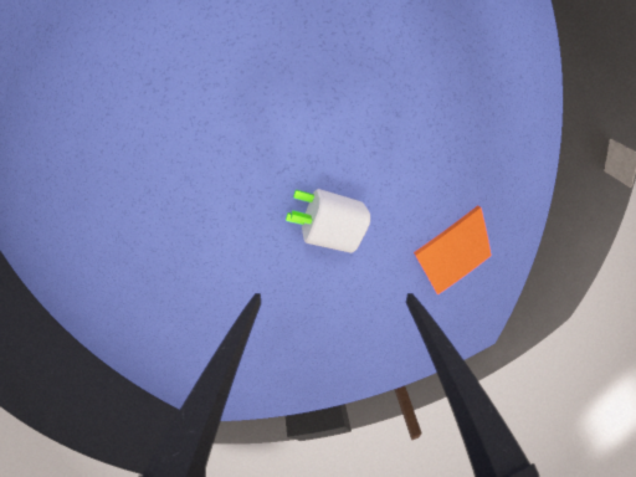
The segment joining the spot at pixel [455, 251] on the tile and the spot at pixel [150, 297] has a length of 37.8 centimetres.
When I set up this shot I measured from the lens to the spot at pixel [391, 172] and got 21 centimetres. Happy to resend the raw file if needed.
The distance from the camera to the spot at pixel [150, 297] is 25.2 centimetres.
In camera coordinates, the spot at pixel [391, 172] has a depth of 21 centimetres.
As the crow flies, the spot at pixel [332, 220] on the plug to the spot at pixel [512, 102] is 23.7 centimetres.
